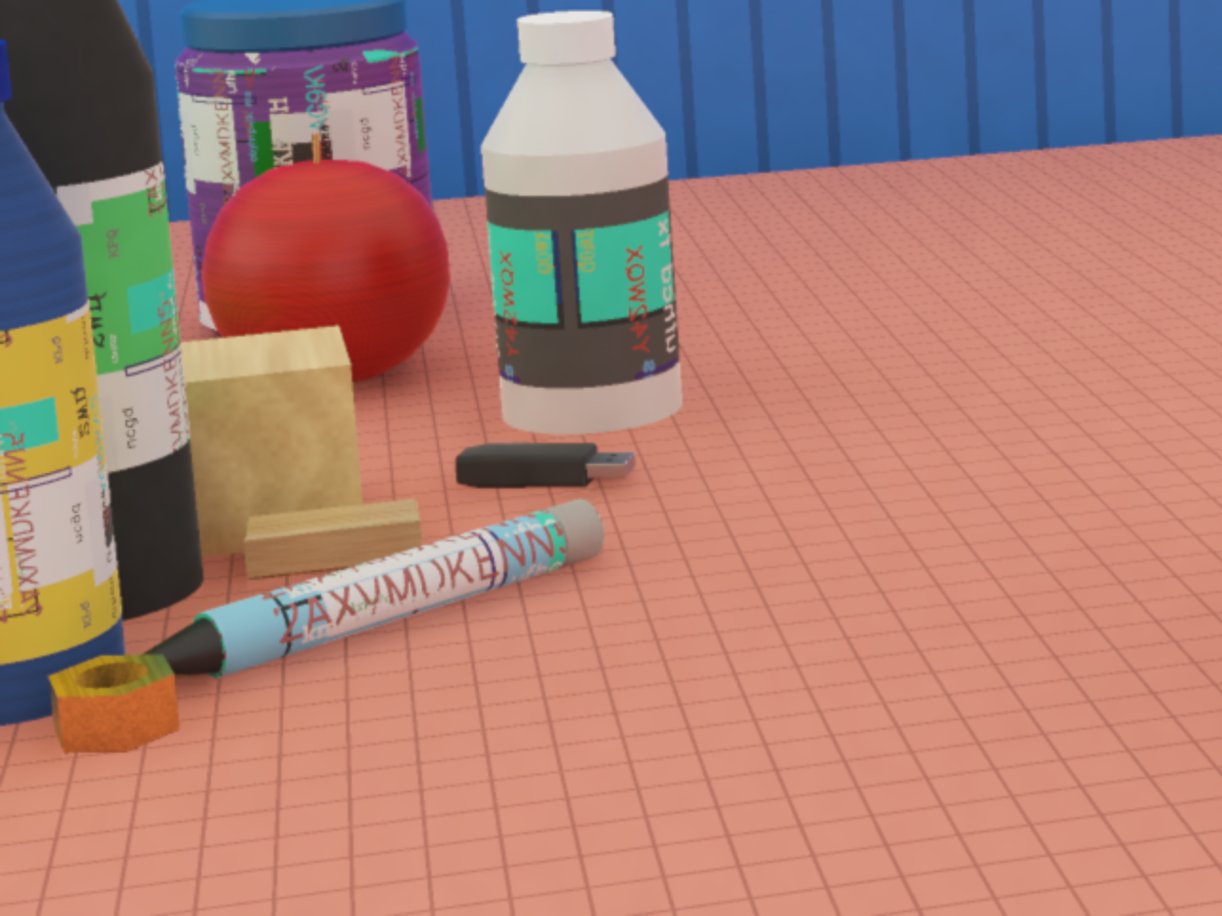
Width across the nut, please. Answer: 2.7 centimeters.
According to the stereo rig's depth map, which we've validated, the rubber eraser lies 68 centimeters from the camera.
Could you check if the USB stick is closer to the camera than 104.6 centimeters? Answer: Yes.
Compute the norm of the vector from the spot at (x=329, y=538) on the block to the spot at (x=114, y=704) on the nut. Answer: 12.4 centimeters.
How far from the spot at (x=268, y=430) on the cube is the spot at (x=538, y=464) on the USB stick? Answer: 8.4 centimeters.
